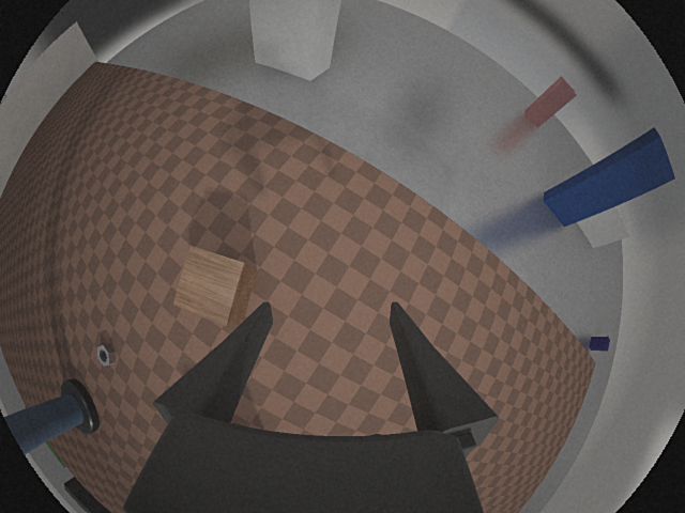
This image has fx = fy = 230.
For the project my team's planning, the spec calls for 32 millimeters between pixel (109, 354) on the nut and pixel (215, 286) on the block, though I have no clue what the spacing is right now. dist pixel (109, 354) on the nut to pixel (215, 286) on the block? 208 millimeters
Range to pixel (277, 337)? 222 millimeters
